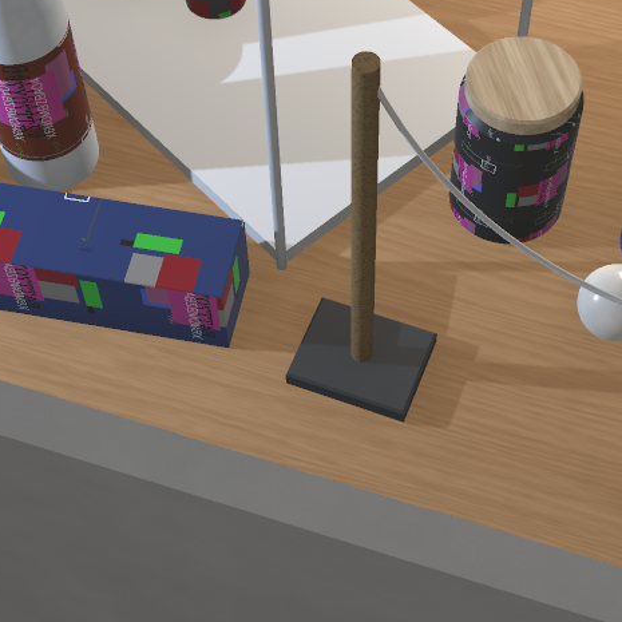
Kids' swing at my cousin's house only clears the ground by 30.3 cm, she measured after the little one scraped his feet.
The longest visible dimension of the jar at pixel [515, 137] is 14.2 cm.
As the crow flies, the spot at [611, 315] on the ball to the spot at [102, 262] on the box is 36.5 cm.
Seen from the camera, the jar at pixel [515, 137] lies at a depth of 98.8 cm.
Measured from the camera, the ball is 100.7 cm away.
